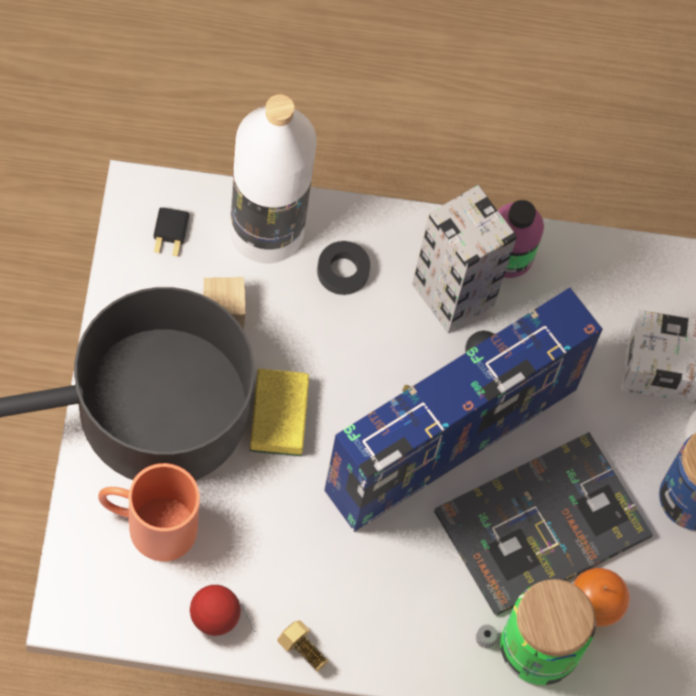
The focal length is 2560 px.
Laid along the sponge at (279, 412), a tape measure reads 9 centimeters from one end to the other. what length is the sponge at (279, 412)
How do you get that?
Actual span = 9.0 cm (from the question)
Answer: 9.0 cm
